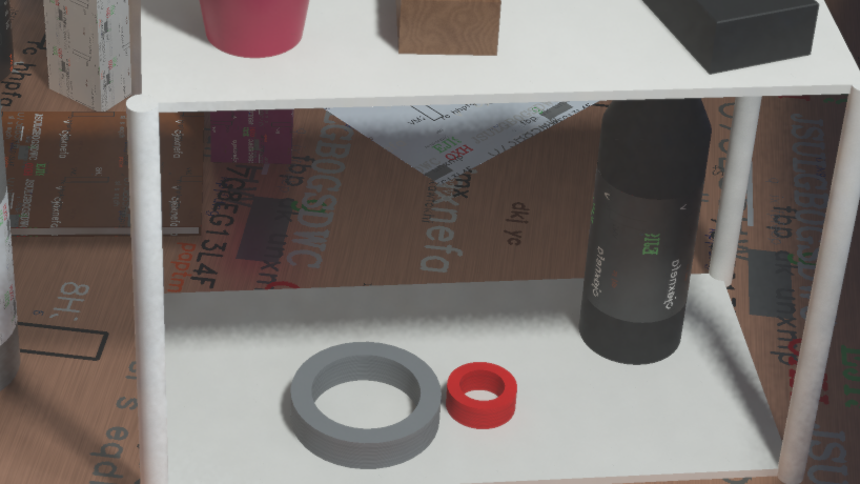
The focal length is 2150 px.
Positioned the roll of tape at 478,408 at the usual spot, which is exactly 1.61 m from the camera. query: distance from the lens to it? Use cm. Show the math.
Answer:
Distance = 161.0 cm, as given
So the depth is 161.0 cm.
